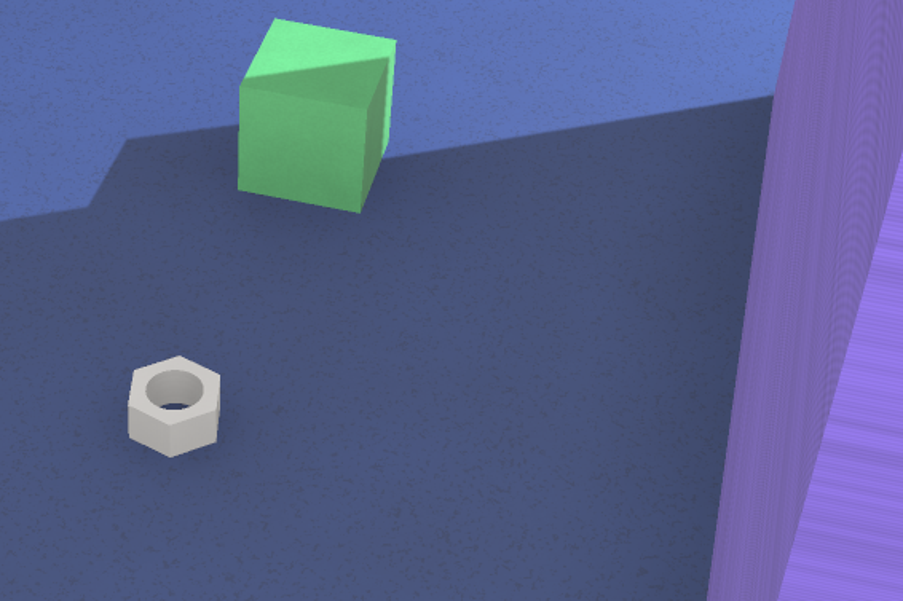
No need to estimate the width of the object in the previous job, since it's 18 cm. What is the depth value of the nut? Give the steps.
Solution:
Actual size ≈ 2.0 cm
Edge pixels: (128, 406), (219, 406)
Size in the image = 219 - 128 = 91 px
Focal length ≈ 1970 px
Distance from the camera = focal length * actual size / size in the image = 1970 * 2.0 / 91 = 43.3 cm
